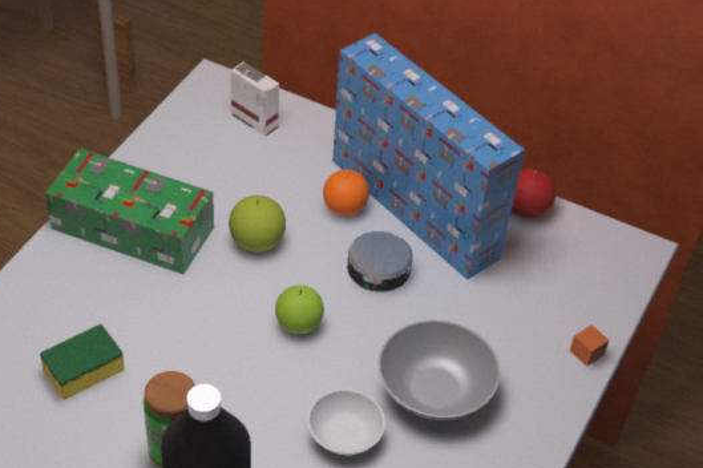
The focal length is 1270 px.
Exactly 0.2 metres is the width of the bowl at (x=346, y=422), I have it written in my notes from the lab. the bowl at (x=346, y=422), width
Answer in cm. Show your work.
Actual size = 20.0 cm, as given
There's nothing to calculate: the width is 20.0 cm.
